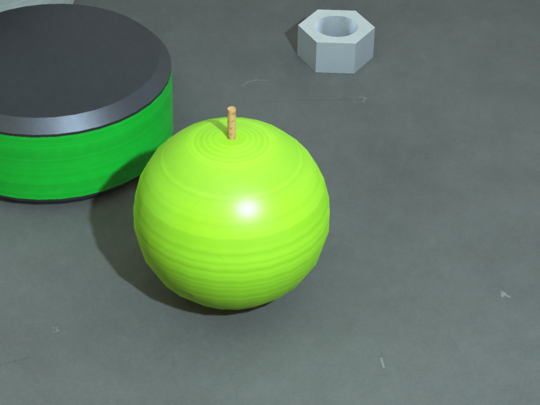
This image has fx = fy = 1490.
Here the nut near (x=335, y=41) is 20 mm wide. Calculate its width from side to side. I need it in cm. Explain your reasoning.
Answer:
Actual size = 2.0 cm (from the question)
Answer: 2.0 cm
